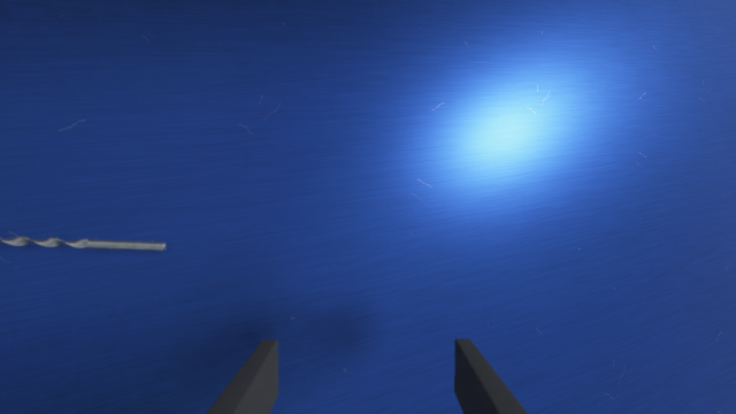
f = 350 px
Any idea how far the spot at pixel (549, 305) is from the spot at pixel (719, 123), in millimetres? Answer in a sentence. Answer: The Euclidean distance from the spot at pixel (549, 305) to the spot at pixel (719, 123) measures 262 mm.
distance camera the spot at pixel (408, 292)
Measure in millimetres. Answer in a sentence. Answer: Along the camera's viewing axis, the spot at pixel (408, 292) is 199 mm out.
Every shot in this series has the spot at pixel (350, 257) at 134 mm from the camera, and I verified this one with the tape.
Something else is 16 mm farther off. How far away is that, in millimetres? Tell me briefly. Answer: It works out to 150 mm.
